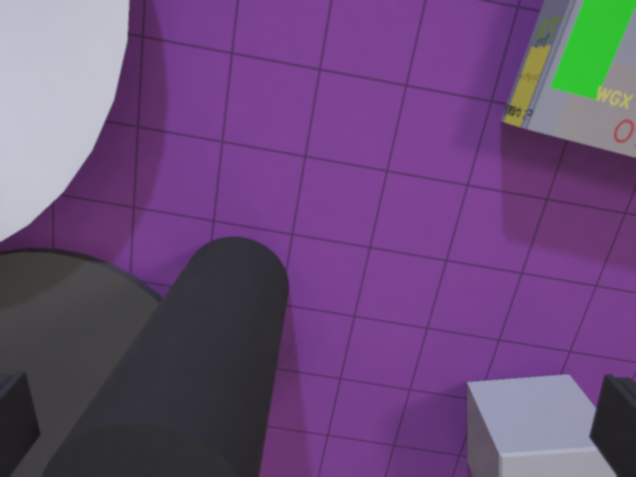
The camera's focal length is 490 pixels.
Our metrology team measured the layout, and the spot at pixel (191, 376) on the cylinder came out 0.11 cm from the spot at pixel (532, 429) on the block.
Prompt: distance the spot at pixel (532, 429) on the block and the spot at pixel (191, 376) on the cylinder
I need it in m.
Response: About 0.113 m, going by the photo. Is 0.11 cm a typo?

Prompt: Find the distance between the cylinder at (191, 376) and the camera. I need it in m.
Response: About 0.089 m

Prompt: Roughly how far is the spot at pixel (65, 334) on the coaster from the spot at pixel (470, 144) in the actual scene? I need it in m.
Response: About 0.147 m

